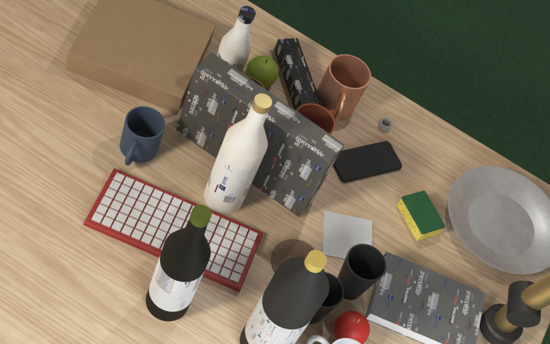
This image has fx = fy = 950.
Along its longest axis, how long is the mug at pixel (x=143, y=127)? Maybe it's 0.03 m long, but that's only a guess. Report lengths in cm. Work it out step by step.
Distance from the camera ≈ 177.5 cm
Edge pixels: (136, 161), (148, 107)
Span in the image = √((148 - 136)² + (161 - 107)²) = 55 px
Real span = distance from the camera × span in the image / focal length = 177.5 × 55 / 950 = 10.3 cm
